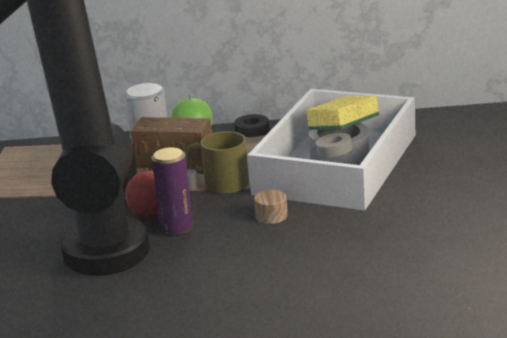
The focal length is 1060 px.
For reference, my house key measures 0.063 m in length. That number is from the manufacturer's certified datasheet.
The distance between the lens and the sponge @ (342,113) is 1.8 m.
